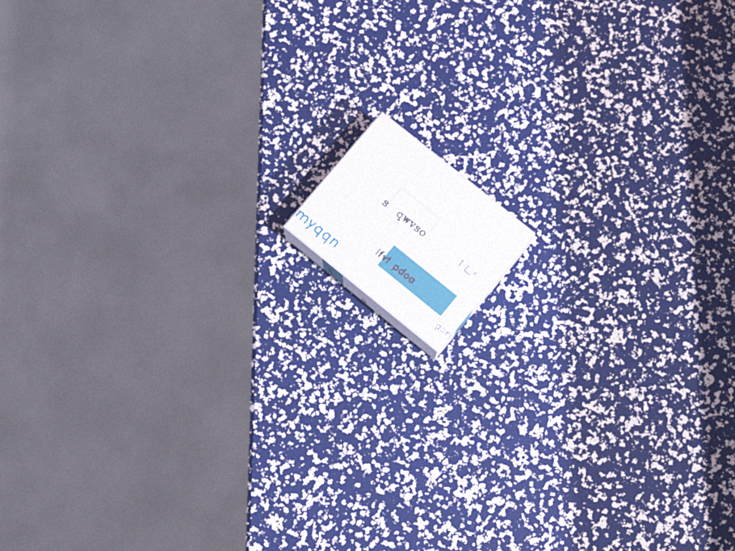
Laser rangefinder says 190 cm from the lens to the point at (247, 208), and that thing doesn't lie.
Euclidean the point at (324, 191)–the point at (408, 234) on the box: 5.7 cm
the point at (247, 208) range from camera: 190 cm
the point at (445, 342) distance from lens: 91.3 cm
